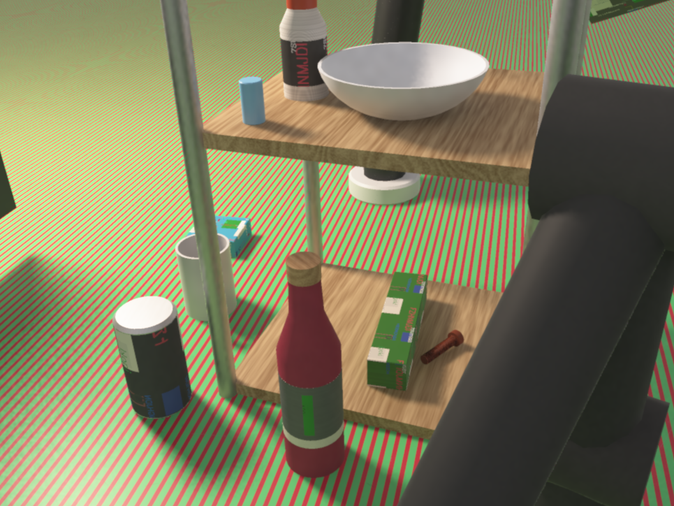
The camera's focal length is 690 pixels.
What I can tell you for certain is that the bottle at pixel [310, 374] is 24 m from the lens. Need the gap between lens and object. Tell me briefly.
I think there's been a mix-up: it looks like 0.611 m, not 24 m.
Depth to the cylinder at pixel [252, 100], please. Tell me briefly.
Its depth is about 0.625 m.
